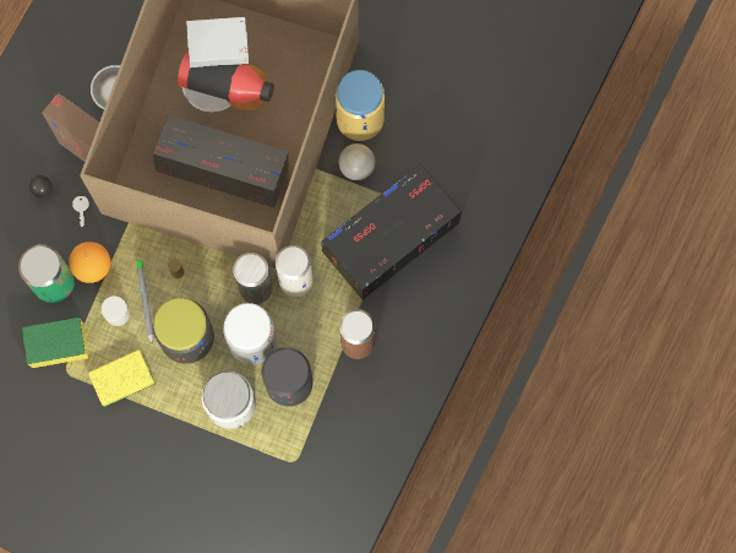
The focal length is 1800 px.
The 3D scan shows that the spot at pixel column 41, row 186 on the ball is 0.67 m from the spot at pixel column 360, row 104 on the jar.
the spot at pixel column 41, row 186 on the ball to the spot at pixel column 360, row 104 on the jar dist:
0.67 m.
